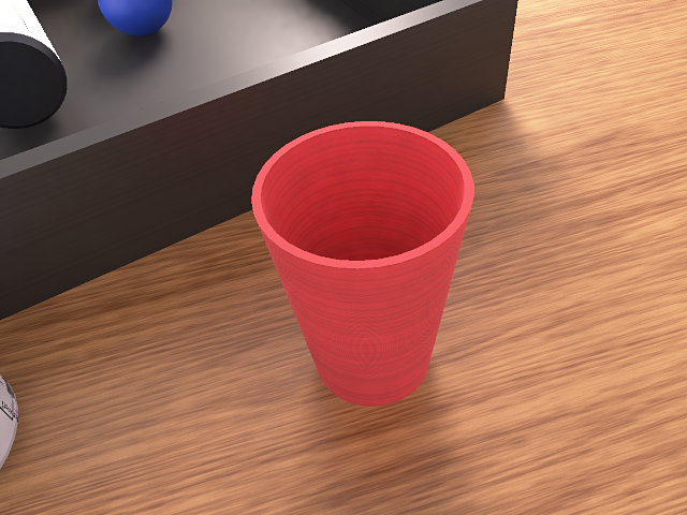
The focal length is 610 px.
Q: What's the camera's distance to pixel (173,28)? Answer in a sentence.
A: Pixel (173,28) sits about 50.3 centimeters away.
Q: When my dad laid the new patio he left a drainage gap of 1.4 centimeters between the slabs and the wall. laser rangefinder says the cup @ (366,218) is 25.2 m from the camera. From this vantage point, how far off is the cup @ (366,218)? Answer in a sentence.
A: That 25.2 m doesn't fit this picture. I'd estimate 25.2 centimeters.
